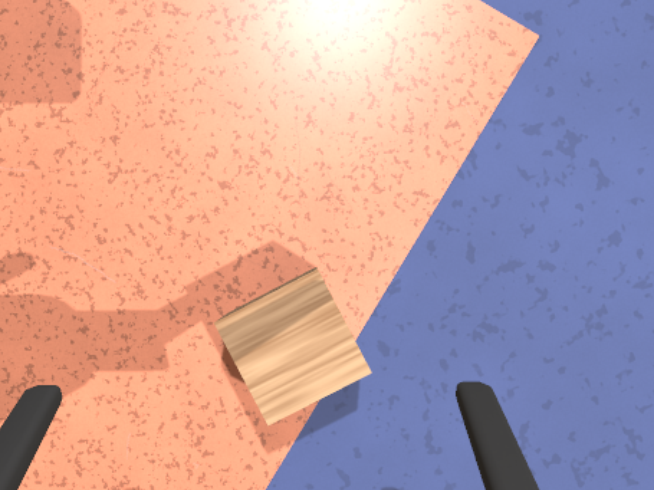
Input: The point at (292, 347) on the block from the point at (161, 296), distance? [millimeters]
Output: 59 mm
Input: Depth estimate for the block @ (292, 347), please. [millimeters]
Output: Maybe 186 mm.
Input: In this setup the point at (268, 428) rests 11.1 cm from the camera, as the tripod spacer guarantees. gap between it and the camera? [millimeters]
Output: The stated value is 111 mm.
